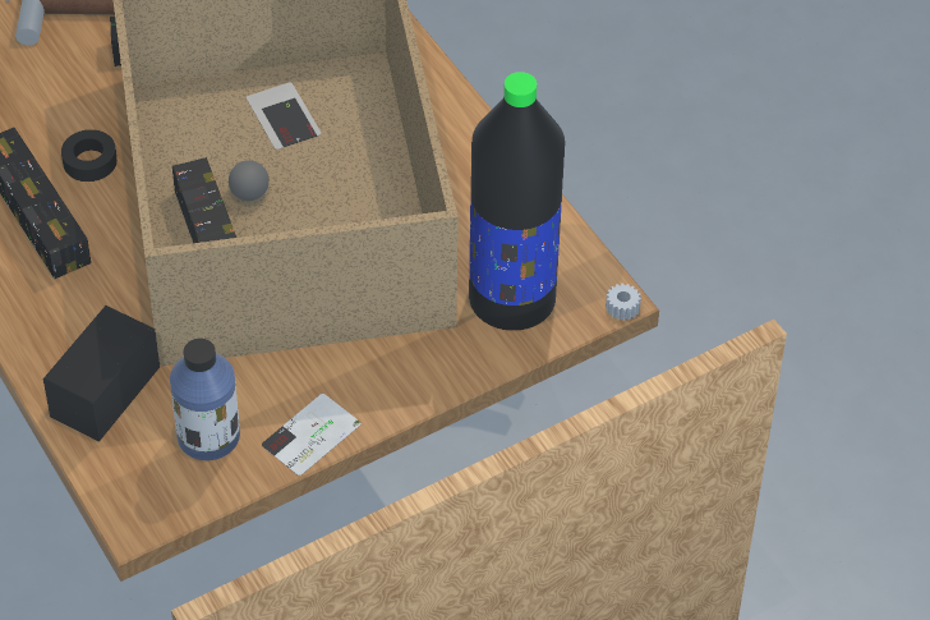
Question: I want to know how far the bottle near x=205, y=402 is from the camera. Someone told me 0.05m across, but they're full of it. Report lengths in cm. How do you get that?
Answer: Actual size ~ 5.9 cm
Endpoints: (173, 402), (235, 396)
Size in pixels = sqrt((235 - 173)**2 + (402 - 396)**2) = 62 px
Focal length ~ 2520 px
Depth = focal length * actual size / size in pixels = 2520 * 5.9 / 62 = 239.8 cm
